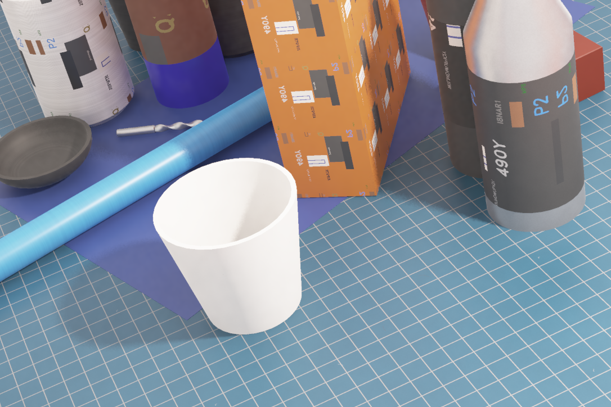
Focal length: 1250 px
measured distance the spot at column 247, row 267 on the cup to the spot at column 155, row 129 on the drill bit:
27 cm.
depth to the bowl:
96 cm.
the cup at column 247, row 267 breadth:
8 cm.
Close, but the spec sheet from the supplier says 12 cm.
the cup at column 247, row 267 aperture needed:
12 cm.
